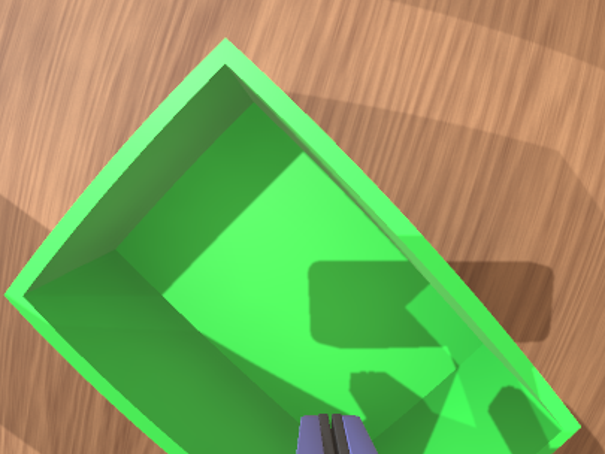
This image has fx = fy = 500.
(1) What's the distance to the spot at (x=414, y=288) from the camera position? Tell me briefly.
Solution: 0.148 m or so.
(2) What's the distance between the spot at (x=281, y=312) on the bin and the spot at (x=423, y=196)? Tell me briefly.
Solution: ~0.055 m
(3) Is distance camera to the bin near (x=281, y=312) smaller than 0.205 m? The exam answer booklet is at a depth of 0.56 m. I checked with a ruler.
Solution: yes
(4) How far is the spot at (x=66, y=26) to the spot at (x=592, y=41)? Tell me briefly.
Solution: 0.17 m
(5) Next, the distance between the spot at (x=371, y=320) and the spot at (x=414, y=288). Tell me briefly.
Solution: 0.016 m
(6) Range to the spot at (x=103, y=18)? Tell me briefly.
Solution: Maybe 0.14 m.
